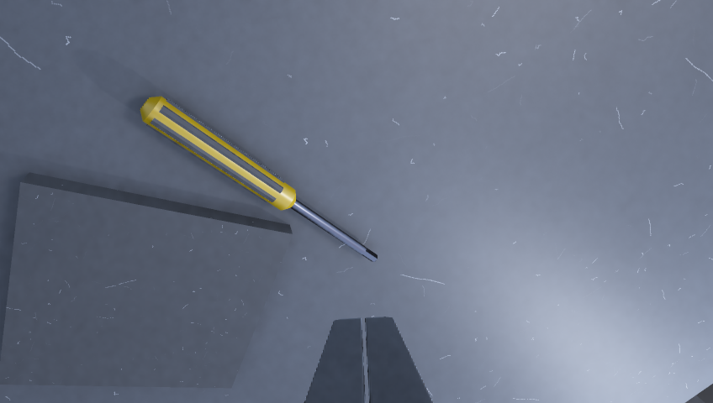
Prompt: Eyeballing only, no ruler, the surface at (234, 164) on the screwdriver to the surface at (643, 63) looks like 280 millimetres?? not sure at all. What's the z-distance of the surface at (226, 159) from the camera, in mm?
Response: About 168 millimetres

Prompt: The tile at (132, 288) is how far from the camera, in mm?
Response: About 186 millimetres

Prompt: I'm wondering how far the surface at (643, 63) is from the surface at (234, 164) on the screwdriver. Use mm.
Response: About 225 millimetres

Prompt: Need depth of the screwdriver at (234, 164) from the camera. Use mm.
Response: About 170 millimetres

